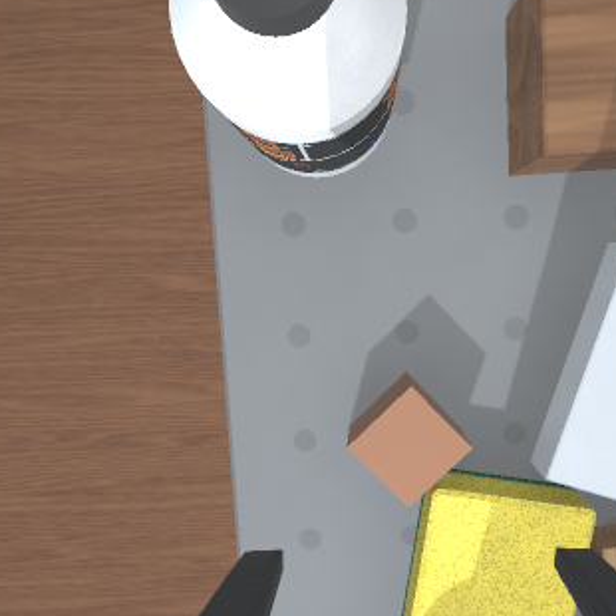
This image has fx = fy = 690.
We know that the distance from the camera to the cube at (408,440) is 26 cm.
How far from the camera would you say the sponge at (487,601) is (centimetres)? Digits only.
26.3
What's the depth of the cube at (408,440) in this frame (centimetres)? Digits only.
26
